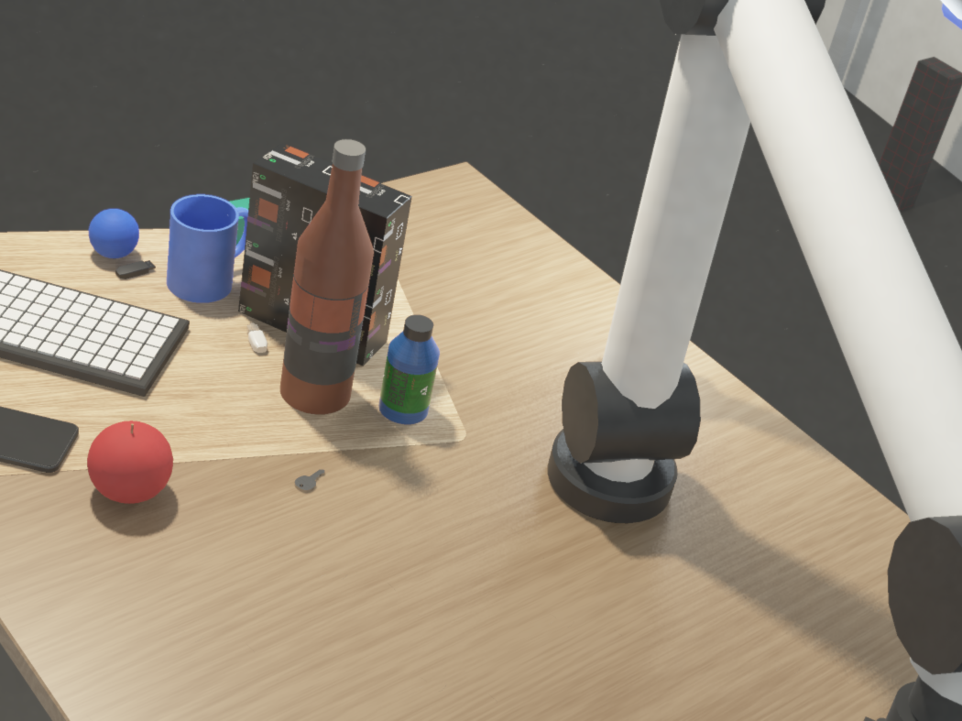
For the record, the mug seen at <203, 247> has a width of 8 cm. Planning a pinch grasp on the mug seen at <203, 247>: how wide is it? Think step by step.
Physical size ≈ 8.0 cm, as given
There's nothing to calculate: the width is 8.0 cm.
